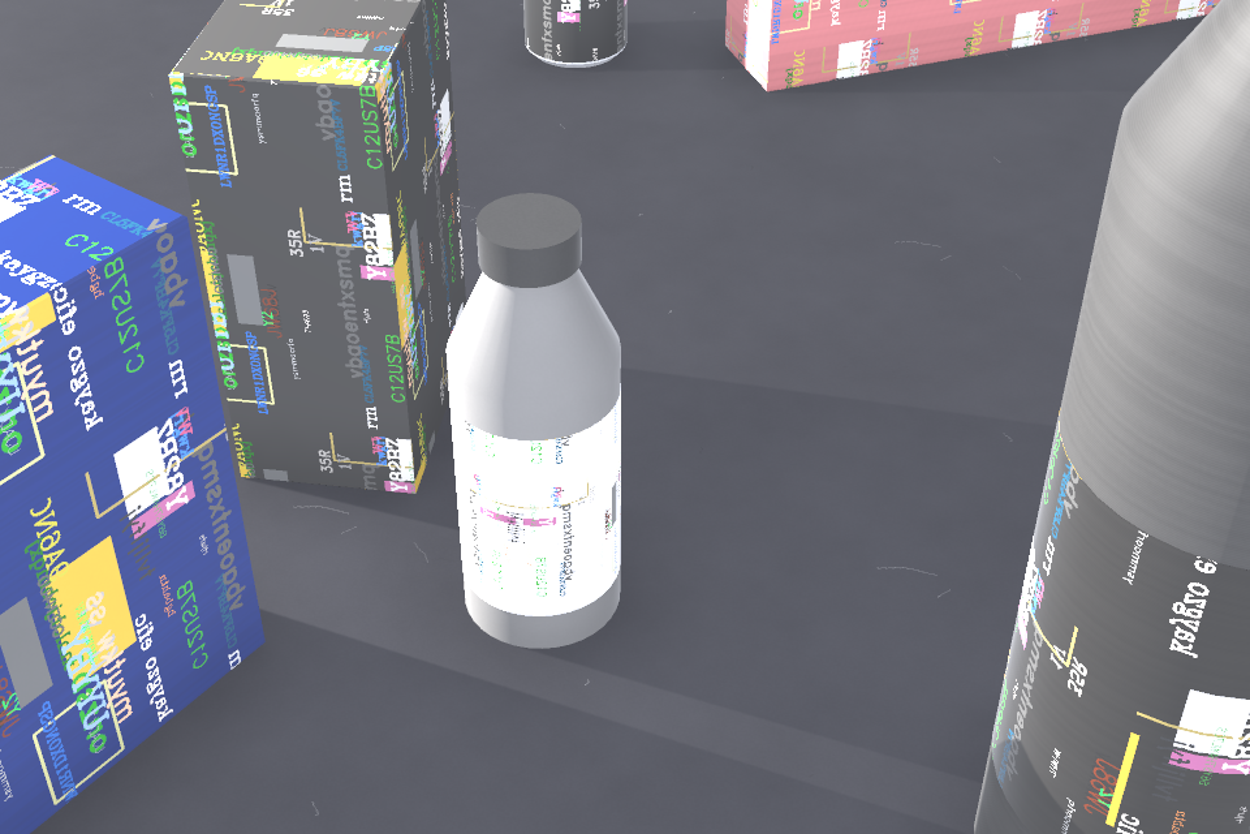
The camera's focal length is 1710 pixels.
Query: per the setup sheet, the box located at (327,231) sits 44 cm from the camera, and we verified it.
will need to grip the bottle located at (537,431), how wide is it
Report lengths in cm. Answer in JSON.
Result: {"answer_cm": 4.1}
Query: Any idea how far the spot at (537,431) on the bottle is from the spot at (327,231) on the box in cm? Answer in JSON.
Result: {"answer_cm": 8.5}
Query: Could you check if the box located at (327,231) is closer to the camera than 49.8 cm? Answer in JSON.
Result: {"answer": true}
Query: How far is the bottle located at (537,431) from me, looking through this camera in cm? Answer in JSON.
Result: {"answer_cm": 40.1}
